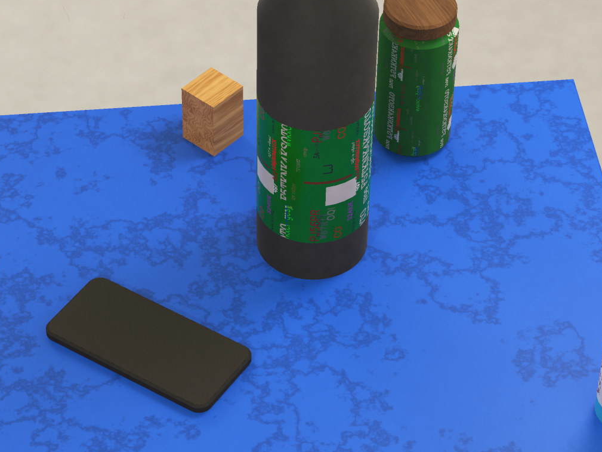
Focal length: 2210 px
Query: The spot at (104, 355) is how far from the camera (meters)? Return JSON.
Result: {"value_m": 1.65}
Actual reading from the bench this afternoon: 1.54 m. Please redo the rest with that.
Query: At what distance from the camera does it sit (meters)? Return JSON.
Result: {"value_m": 1.54}
